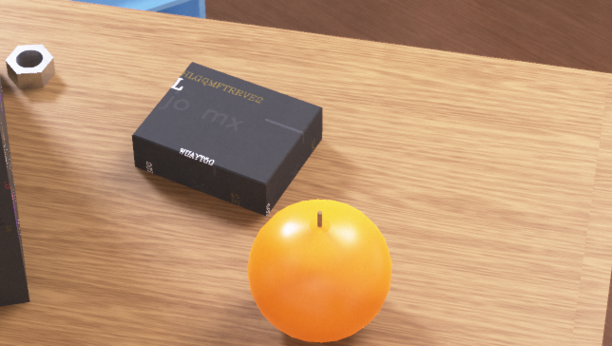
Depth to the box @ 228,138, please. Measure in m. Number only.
1.074
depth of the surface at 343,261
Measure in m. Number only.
0.957
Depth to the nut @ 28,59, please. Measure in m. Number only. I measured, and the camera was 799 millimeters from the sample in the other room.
1.154
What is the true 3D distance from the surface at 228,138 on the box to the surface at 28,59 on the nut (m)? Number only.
0.16
